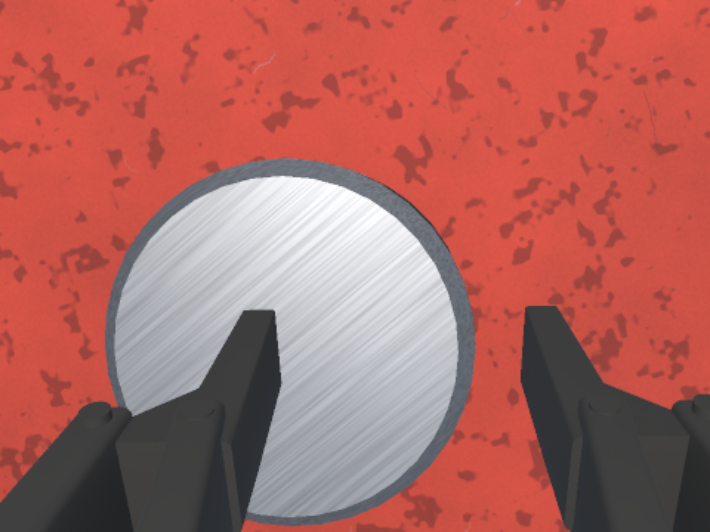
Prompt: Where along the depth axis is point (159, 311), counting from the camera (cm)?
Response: Approx. 16.2 cm.

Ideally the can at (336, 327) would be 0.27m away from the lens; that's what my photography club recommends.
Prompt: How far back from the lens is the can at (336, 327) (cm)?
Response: Approx. 15.9 cm.

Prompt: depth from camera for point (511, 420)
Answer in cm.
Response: Approx. 19.2 cm.

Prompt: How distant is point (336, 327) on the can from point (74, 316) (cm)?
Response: Approx. 8.4 cm.

